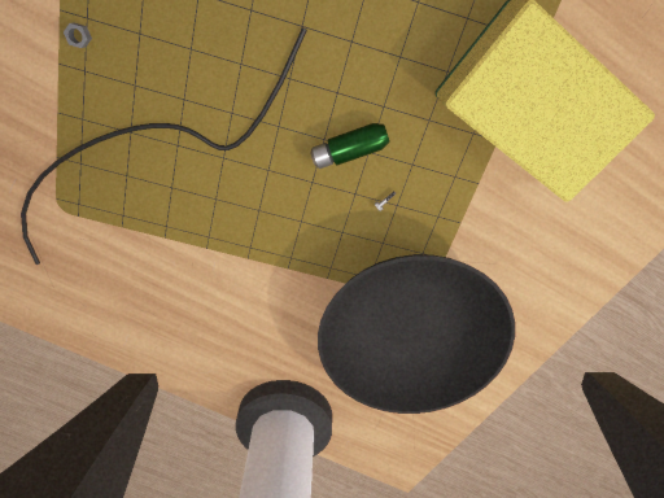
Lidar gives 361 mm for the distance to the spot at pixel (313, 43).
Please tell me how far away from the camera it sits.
361 mm
